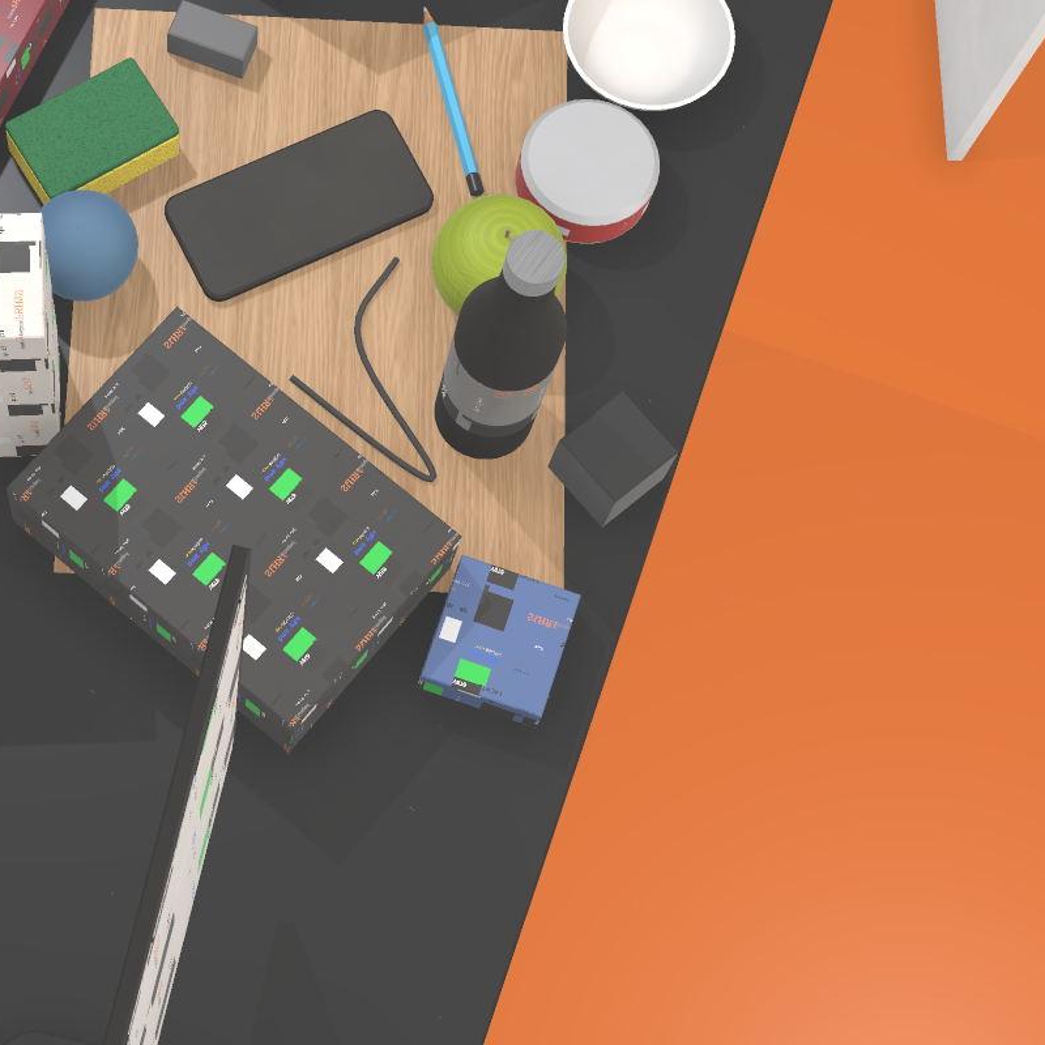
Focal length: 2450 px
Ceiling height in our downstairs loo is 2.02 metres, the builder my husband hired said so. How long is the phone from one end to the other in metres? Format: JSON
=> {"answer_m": 0.16}
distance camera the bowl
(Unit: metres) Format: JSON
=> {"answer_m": 1.55}
